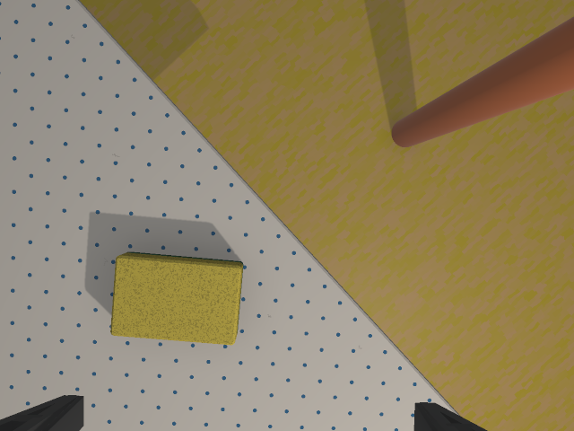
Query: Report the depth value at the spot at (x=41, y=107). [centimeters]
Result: Approx. 38.5 cm
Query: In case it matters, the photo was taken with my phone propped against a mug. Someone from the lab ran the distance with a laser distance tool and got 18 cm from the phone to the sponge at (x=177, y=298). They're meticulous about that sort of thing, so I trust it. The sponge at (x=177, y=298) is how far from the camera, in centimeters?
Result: 18 cm
